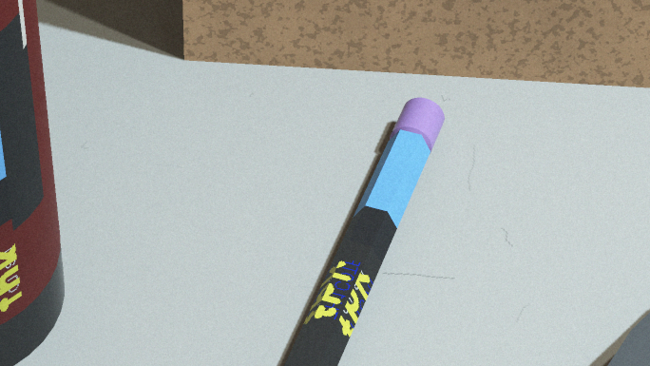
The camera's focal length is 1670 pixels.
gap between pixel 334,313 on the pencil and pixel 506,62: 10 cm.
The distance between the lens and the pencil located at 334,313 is 35.1 cm.
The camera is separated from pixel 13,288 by 33.6 cm.
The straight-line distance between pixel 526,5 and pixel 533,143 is 3.3 cm.
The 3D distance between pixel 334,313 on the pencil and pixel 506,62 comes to 10 cm.
